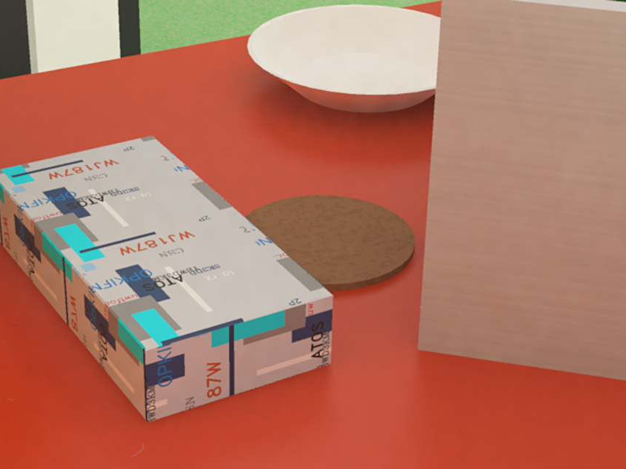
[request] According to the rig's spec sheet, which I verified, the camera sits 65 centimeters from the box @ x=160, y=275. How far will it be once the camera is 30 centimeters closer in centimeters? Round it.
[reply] That comes to 35 centimeters.
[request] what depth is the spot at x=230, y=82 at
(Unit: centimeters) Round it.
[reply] The distance between the lens and the spot at x=230, y=82 is 93 centimeters.
